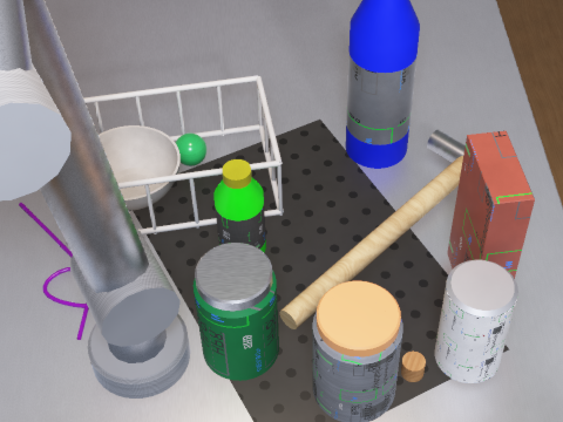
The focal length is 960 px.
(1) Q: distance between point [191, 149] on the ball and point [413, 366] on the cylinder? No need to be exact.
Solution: about 38 centimetres
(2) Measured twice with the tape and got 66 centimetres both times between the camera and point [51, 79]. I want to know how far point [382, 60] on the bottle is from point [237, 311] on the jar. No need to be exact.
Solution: about 33 centimetres
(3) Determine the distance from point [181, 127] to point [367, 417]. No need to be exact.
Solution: about 45 centimetres
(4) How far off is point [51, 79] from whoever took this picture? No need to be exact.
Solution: 66 centimetres
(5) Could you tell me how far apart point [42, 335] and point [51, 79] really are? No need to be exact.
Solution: about 42 centimetres
